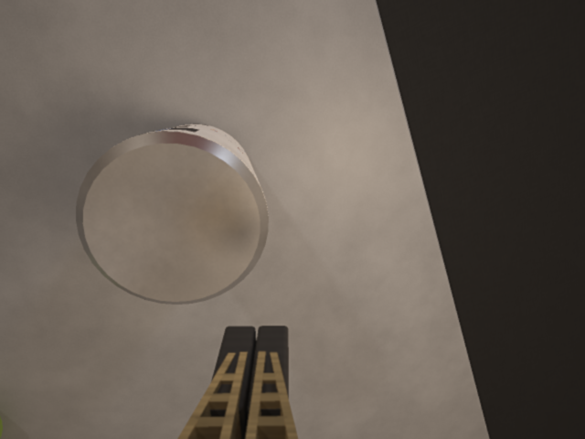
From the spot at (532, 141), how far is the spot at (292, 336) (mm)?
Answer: 1537
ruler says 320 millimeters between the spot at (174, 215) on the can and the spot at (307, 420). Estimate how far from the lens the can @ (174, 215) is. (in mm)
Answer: 130
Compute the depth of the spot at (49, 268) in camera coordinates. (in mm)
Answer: 243
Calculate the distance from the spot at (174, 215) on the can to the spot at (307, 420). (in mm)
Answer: 320
